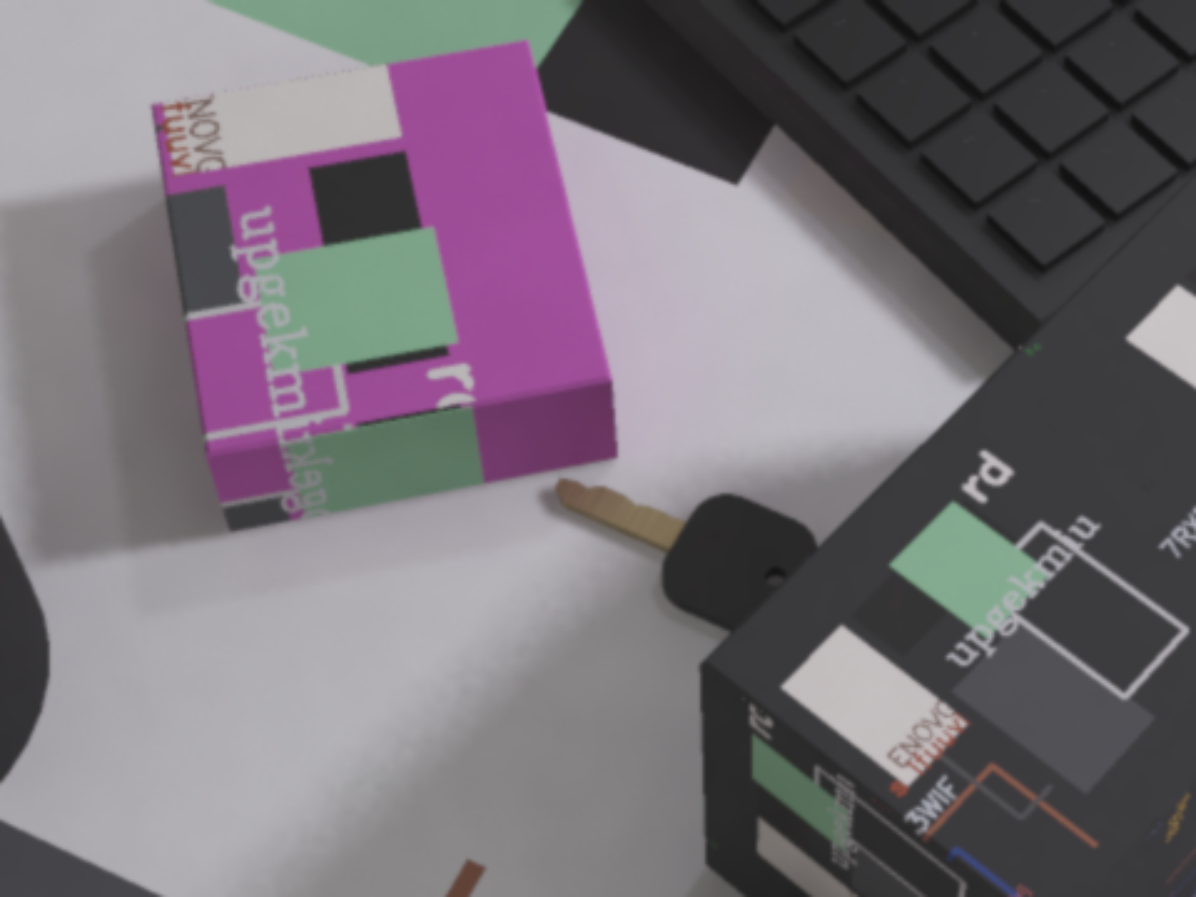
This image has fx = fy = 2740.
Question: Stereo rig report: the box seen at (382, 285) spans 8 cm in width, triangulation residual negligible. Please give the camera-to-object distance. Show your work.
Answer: Actual size = 8.0 cm, as given
Endpoints: (185, 319), (579, 244)
Size in the image = sqrt((579 - 185)^2 + (319 - 244)^2) = 401 px
Distance from the camera = focal length * actual size / size in the image = 2740 * 8.0 / 401 = 54.7 cm
